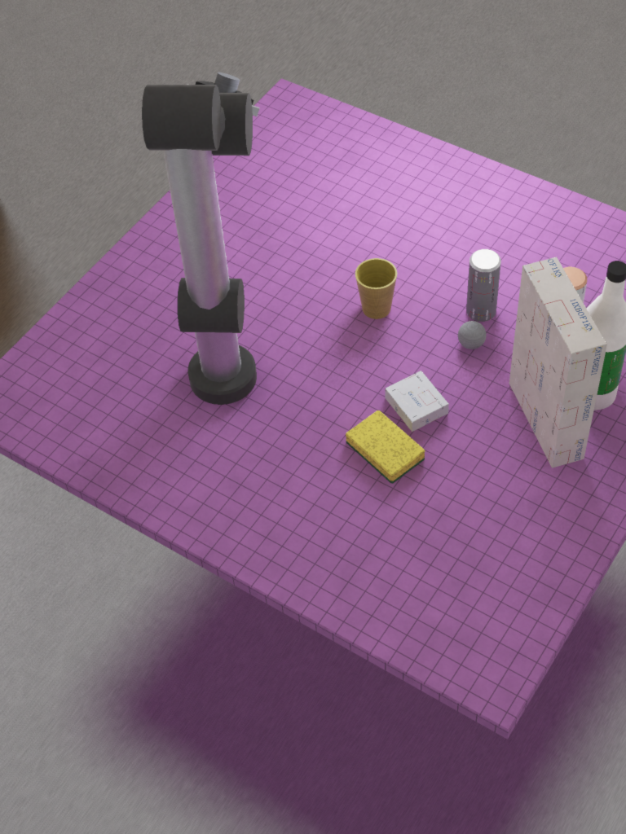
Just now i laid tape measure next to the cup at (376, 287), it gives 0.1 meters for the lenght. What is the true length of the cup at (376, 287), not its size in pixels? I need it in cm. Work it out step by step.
Actual size = 10.0 cm (your figure)
So the length is 10.0 cm.
